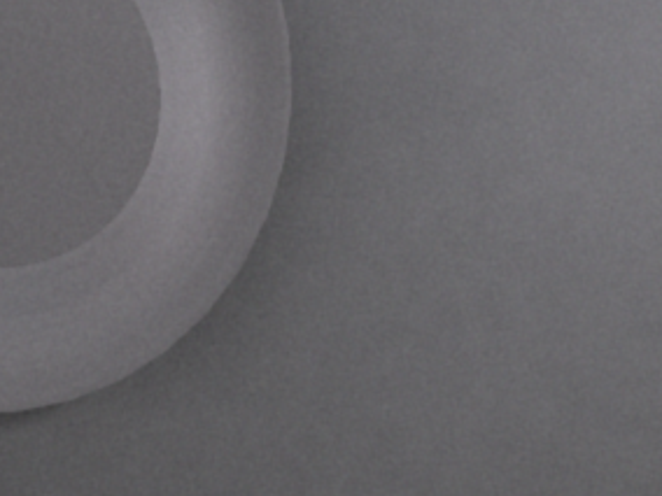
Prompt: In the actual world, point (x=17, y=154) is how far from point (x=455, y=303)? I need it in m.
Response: 0.15 meters.

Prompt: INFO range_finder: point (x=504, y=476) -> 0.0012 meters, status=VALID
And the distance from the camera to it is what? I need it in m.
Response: That 0.0012 meters doesn't fit this picture. I'd estimate 0.23 meters.

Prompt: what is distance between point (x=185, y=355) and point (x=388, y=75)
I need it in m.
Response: 0.11 meters.

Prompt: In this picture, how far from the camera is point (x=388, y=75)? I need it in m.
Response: 0.21 meters.

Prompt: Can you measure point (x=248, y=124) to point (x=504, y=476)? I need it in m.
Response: 0.14 meters.

